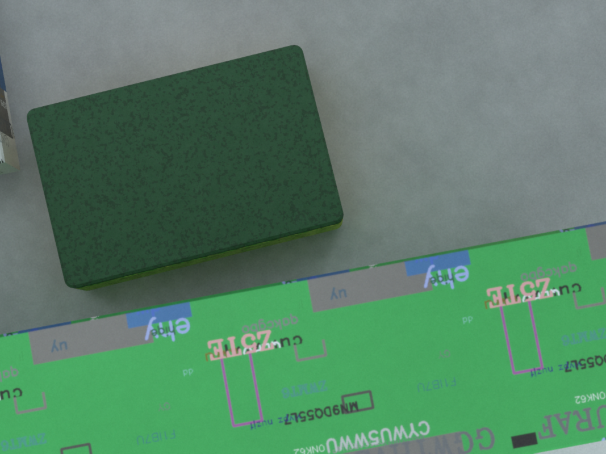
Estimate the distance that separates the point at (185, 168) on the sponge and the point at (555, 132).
0.144 metres
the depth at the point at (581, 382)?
0.362 metres
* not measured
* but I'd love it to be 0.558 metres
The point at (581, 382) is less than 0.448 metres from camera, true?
yes
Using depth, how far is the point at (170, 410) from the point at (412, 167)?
0.198 metres
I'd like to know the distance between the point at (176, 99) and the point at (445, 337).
0.179 metres
